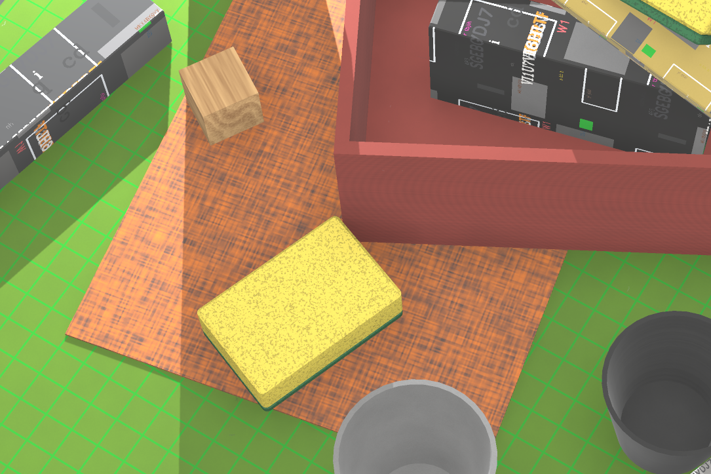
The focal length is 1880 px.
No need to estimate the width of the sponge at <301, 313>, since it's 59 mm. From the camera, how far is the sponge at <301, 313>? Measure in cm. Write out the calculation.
Actual size ≈ 5.9 cm (your figure)
Edge pixels: (266, 262), (337, 361)
Apparent size = √((337 - 266)² + (361 - 262)²) = 122 px
Distance from the camera = focal length × actual size / apparent size = 1880 × 5.9 / 122 = 90.9 cm
